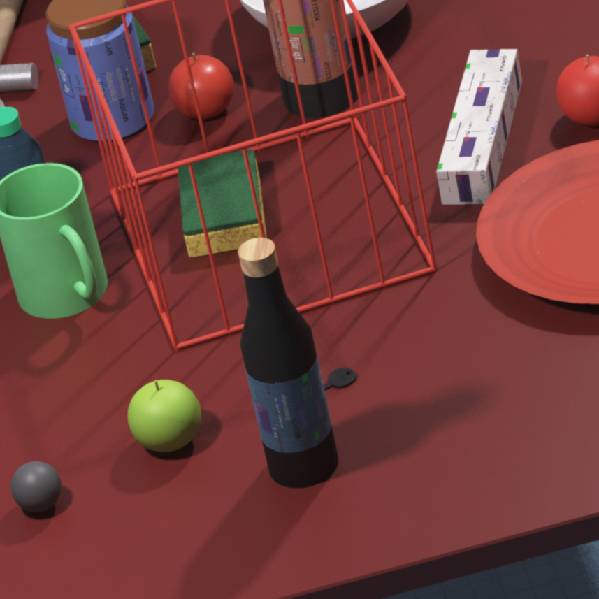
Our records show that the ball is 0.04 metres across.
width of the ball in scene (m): 0.04
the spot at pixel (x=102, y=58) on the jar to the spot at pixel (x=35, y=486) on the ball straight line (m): 0.53
